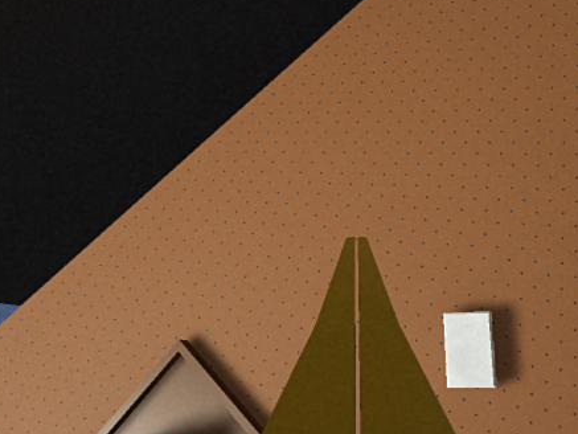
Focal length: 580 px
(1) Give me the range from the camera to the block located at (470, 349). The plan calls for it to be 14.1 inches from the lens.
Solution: 15.3 inches
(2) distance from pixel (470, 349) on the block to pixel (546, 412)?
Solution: 2.5 inches
